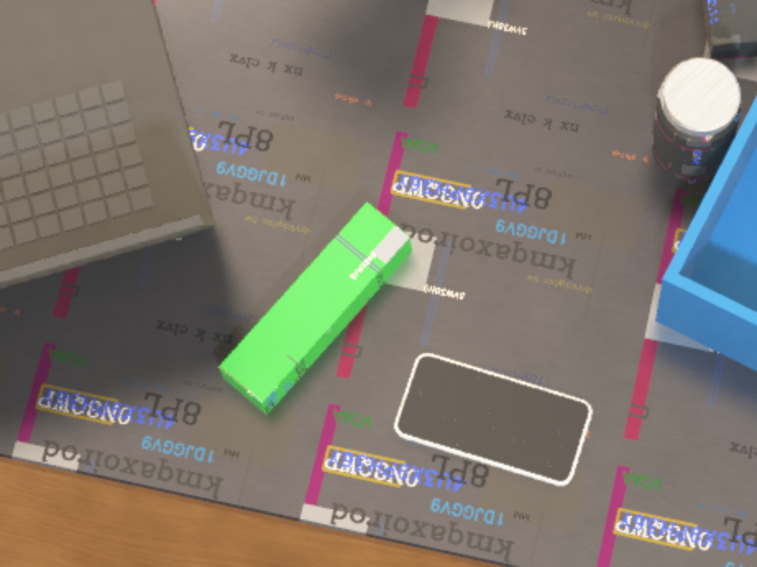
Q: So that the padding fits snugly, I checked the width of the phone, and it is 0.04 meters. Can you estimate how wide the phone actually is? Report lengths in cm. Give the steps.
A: Actual size = 4.0 cm (from the question)
Answer: 4.0 cm
